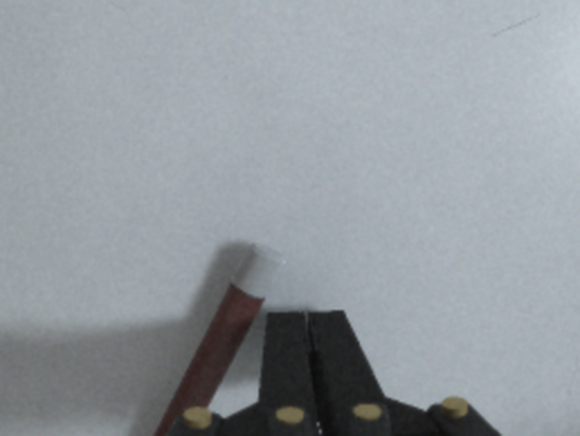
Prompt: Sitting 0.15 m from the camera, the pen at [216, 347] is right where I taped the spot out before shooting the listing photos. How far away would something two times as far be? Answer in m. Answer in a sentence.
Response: That would be 0.3 m.

